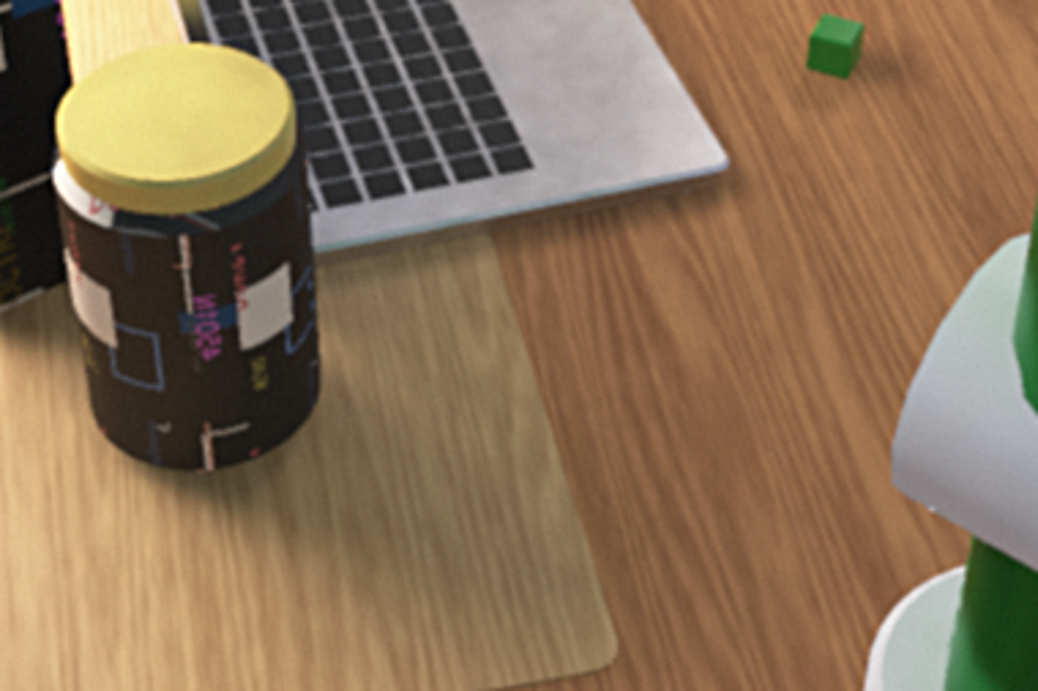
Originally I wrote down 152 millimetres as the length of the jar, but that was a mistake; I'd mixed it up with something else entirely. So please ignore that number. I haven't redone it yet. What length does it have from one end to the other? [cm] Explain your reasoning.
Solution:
Distance ≈ 76.7 cm
Edge pixels: (164, 48), (223, 464)
Apparent span = √((223 - 164)² + (464 - 48)²) = 420 px
Focal length ≈ 2120 px
Physical span = distance × apparent span / focal length = 76.7 × 420 / 2120 = 15.2 cm
